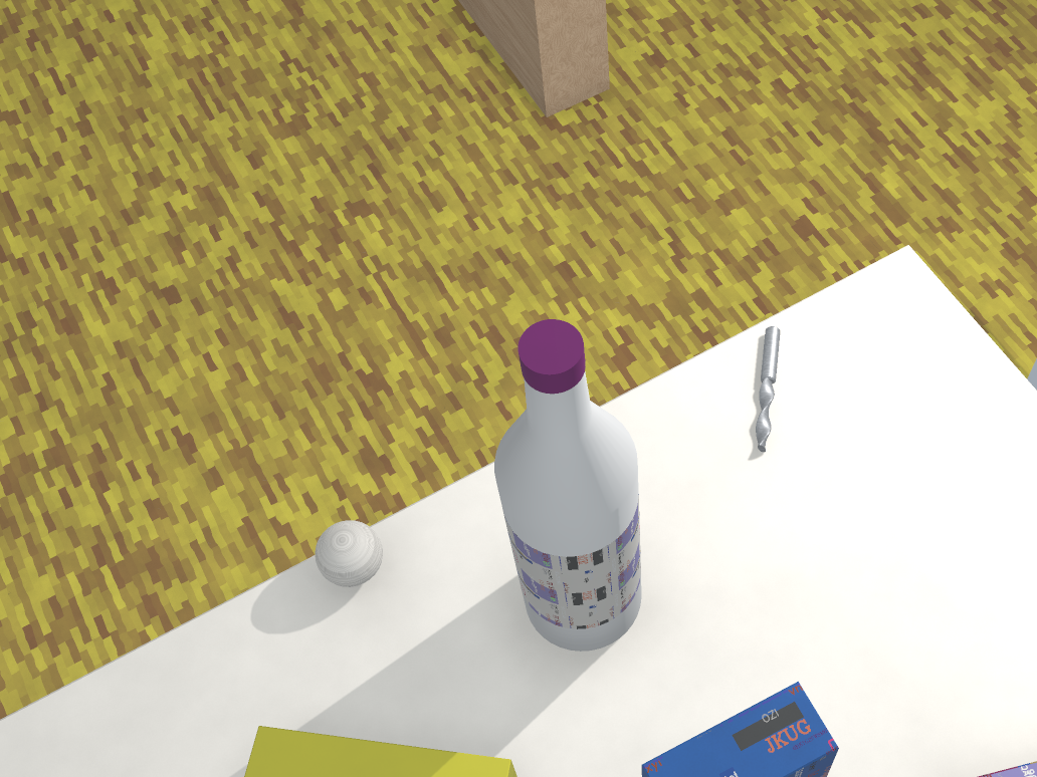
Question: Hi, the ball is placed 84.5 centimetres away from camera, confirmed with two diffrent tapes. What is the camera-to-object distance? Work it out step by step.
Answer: Depth = 84.5 cm (your figure)
So the depth is 84.5 cm.
